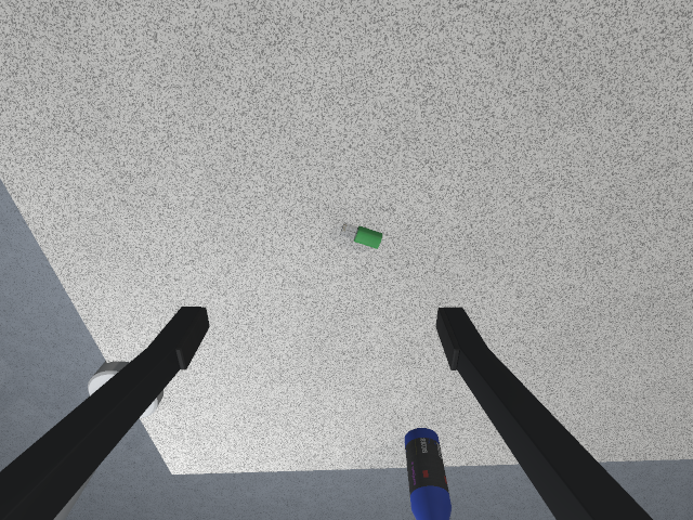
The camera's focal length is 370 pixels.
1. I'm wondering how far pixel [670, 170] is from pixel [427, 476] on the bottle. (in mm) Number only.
416
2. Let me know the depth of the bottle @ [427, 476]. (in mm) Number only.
459
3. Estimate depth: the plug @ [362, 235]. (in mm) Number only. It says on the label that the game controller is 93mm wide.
364
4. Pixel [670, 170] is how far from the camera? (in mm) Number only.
333
